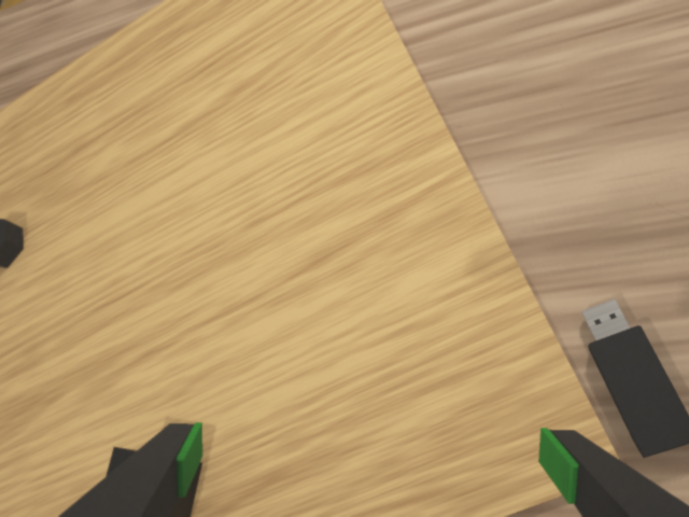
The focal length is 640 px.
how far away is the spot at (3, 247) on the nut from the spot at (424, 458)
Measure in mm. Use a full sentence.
The vector from the spot at (3, 247) on the nut to the spot at (424, 458) has a length of 264 mm.

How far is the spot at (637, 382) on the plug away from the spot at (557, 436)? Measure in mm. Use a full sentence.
Between the spot at (637, 382) on the plug and the spot at (557, 436), the distance is 95 mm.

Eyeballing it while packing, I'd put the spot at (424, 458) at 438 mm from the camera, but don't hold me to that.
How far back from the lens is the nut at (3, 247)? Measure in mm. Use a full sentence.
Along the camera's viewing axis, the nut at (3, 247) is 354 mm out.

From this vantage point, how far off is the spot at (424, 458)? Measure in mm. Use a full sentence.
In camera coordinates, the spot at (424, 458) has a depth of 236 mm.

